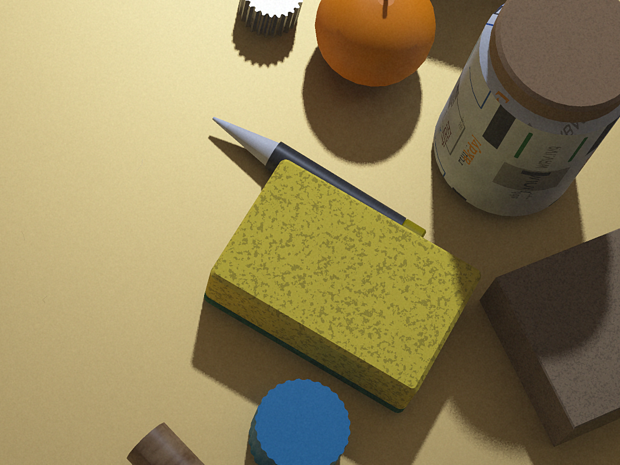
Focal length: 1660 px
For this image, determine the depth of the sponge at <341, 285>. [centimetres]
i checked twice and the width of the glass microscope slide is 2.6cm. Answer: 80.3cm
